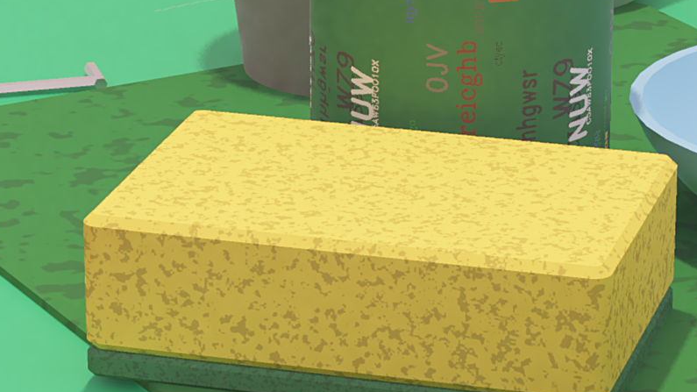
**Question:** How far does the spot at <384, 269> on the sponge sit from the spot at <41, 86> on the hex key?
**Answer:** 232 millimeters

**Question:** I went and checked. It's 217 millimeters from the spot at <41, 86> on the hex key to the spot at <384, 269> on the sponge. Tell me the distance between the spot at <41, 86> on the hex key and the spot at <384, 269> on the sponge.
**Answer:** 217 millimeters

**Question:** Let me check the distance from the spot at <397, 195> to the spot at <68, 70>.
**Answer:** 208 millimeters

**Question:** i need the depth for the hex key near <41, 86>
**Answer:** 897 millimeters

